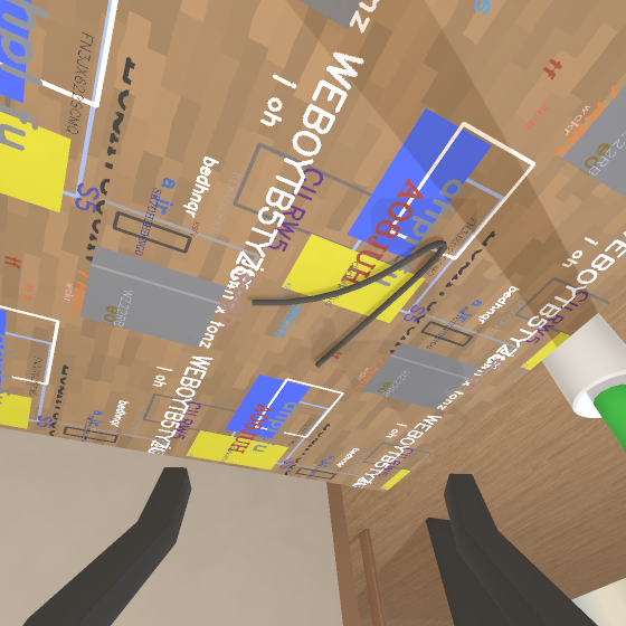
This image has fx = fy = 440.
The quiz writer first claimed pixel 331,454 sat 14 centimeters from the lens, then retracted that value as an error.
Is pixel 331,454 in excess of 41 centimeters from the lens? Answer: yes
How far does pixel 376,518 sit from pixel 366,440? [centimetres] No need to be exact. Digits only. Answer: 237
